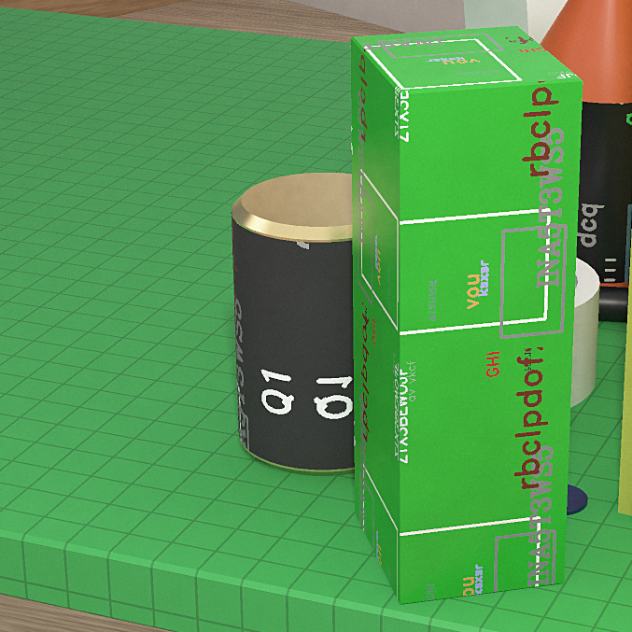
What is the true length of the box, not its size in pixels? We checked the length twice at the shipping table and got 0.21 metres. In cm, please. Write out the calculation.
True size = 21.0 cm, as given
There's nothing to calculate: the length is 21.0 cm.
